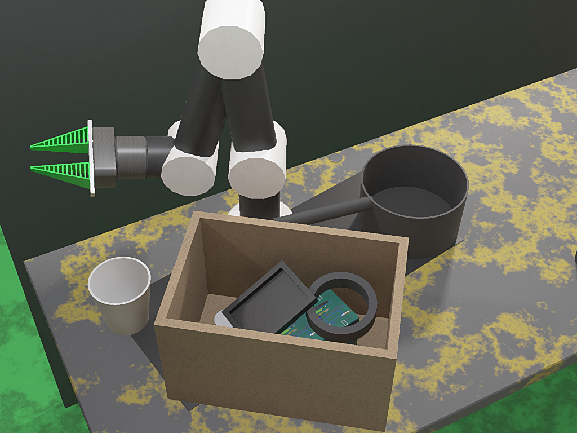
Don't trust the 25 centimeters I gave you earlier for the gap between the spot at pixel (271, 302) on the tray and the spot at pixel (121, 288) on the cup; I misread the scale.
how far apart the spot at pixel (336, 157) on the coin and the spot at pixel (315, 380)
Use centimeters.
54.2

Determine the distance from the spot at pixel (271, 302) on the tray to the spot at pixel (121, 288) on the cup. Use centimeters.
24.9

